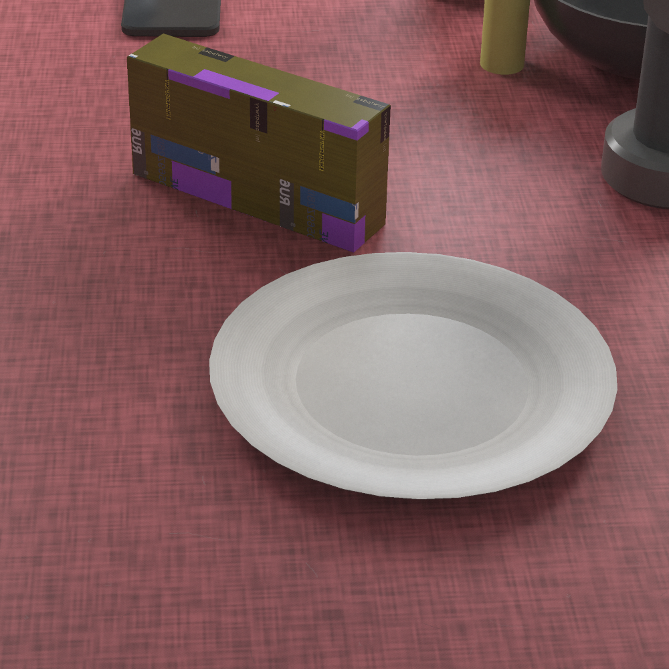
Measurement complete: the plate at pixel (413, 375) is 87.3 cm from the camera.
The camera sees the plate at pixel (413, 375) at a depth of 87.3 cm.
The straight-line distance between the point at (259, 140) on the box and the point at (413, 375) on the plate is 17.1 cm.
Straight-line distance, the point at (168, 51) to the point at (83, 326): 17.6 cm.
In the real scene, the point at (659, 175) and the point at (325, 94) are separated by 19.3 cm, point to point.
